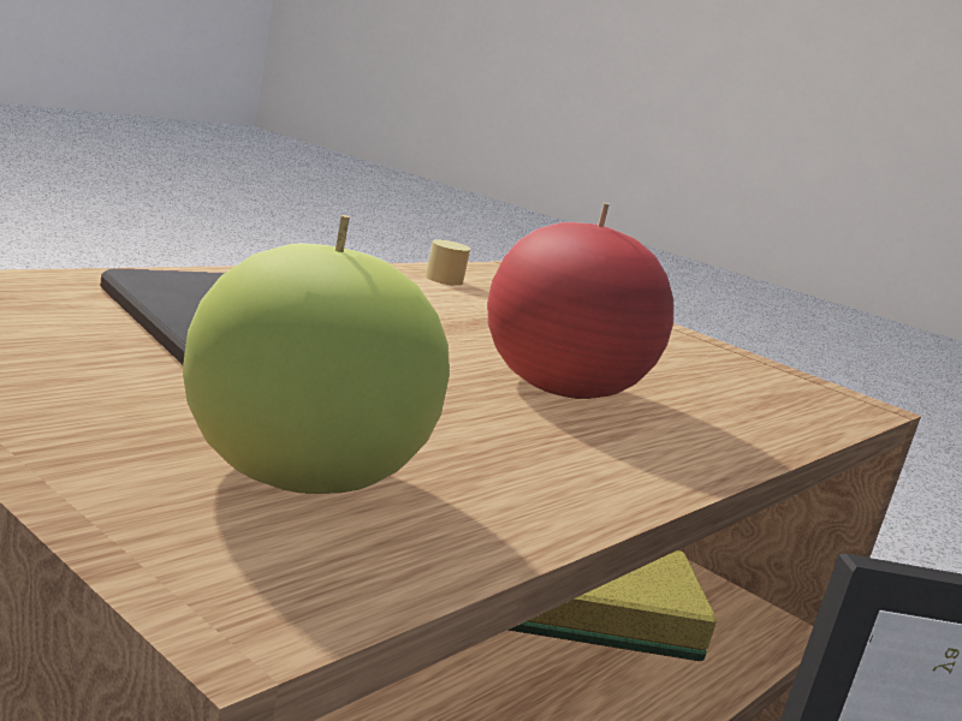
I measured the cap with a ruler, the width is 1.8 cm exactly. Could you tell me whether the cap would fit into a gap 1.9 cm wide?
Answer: Yes
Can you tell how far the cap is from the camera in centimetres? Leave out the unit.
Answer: 49.2
